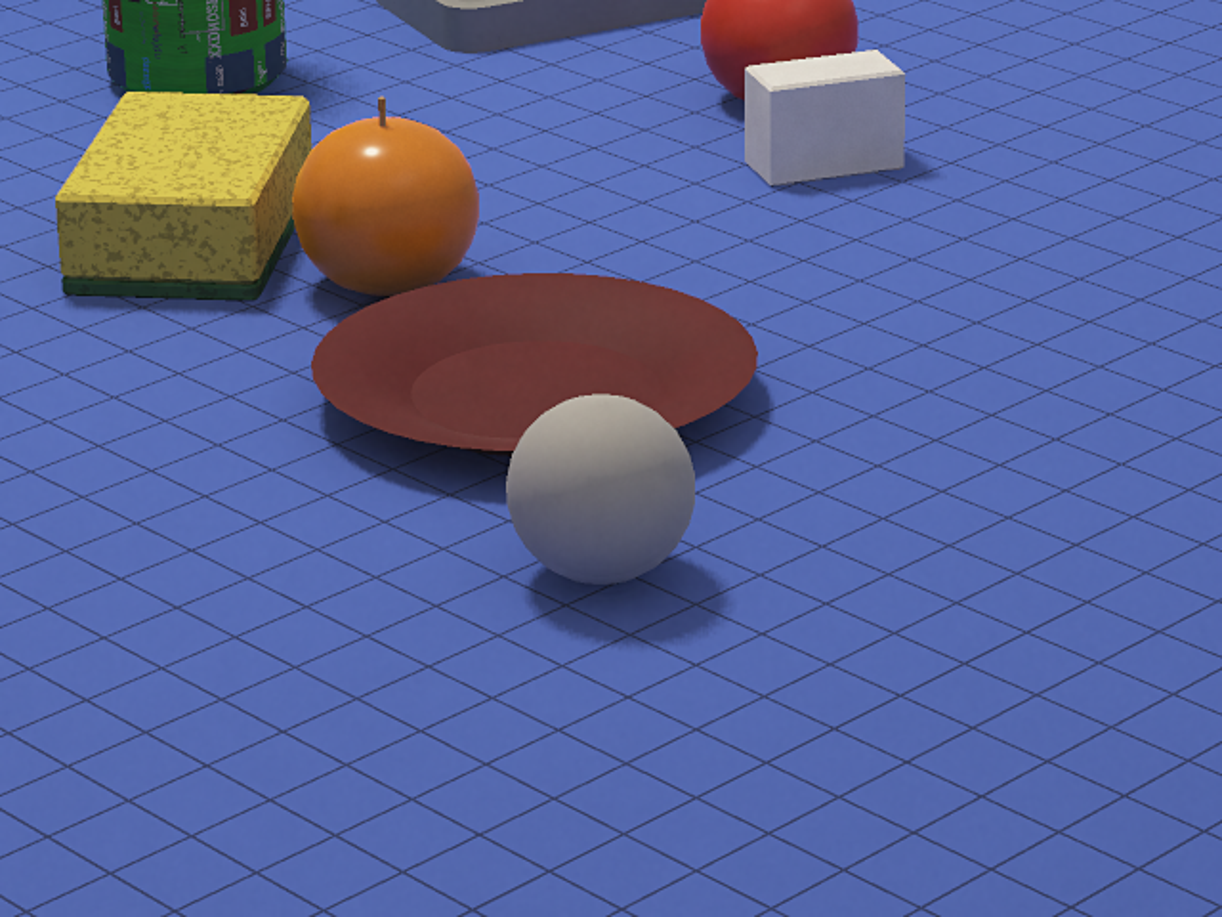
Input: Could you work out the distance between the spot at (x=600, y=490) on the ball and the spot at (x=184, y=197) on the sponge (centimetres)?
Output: 28.8 centimeters
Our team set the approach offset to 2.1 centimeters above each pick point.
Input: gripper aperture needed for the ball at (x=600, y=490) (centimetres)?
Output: 5.5 centimeters
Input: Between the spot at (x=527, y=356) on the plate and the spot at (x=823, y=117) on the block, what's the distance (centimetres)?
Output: 20.2 centimeters
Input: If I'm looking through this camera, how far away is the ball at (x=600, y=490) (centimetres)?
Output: 119.8 centimeters
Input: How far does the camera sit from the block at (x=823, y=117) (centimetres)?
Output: 152.5 centimeters
